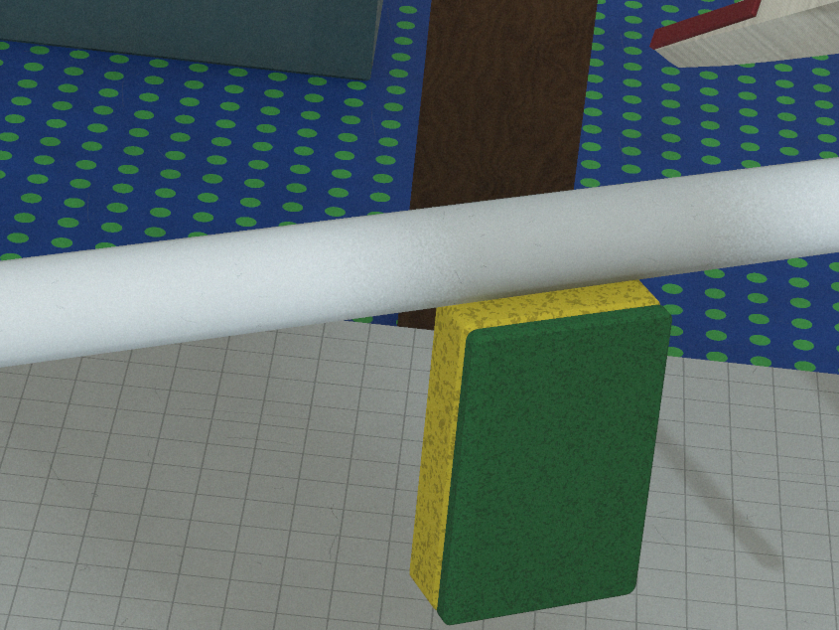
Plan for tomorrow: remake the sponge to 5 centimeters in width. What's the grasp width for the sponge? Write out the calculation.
Distance from the camera ≈ 96.5 cm
Opposite edges: (423, 440), (652, 463)
Apparent span = sqrt((652 - 423)^2 + (463 - 440)^2) = 230 px
Focal length ≈ 3690 px
Physical span = distance from the camera * apparent span / focal length = 96.5 * 230 / 3690 = 6.0 cm
